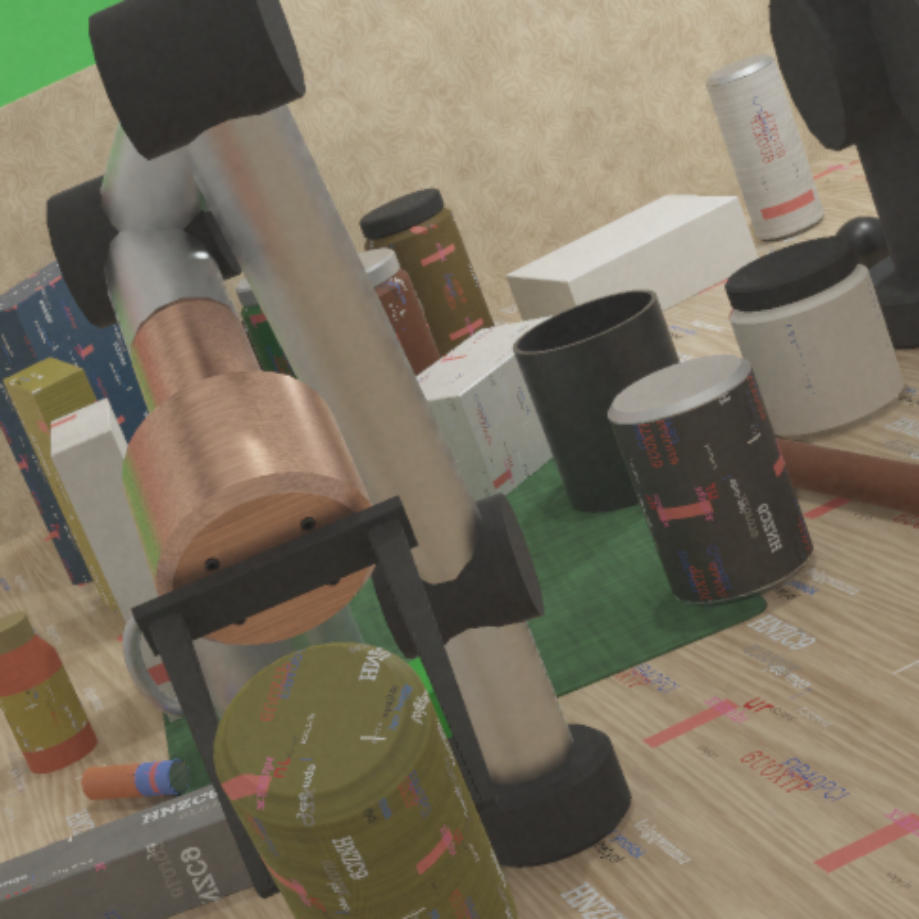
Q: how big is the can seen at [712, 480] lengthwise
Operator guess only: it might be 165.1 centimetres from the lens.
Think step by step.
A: Depth ≈ 115.9 cm
Edge pixels: (671, 366), (750, 596)
Size in pixels = √((750 − 671)² + (596 − 366)²) = 243 px
Focal length ≈ 2300 px
True size = depth × size in pixels / focal length = 115.9 × 243 / 2300 = 12.2 cm
